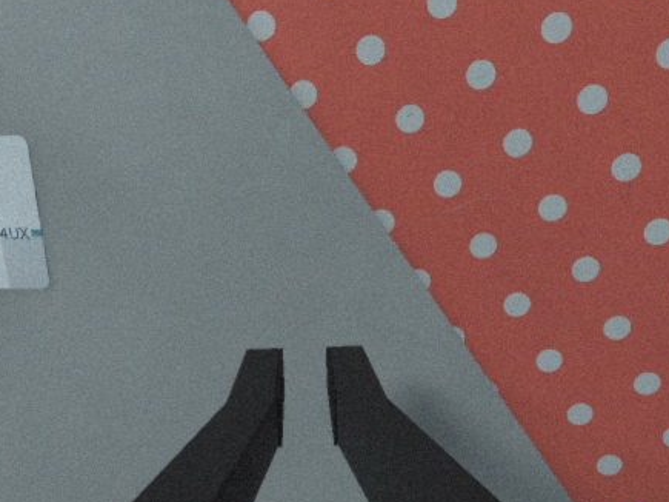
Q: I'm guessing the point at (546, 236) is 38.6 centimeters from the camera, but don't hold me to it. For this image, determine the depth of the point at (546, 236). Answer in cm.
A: About 17.1 centimetres.
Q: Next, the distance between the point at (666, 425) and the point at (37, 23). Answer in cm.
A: About 25.2 centimetres.
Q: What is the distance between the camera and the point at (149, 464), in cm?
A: About 19.3 centimetres.
